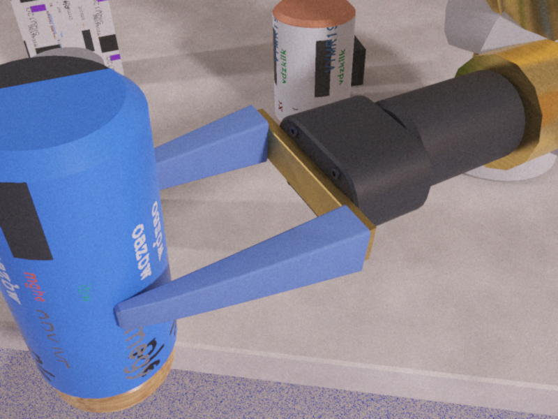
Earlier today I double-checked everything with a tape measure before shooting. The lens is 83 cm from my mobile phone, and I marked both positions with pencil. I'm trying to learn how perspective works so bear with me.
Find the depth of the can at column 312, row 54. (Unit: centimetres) 48
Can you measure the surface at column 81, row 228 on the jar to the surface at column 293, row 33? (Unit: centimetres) 35
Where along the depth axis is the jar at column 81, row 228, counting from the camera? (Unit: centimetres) 17
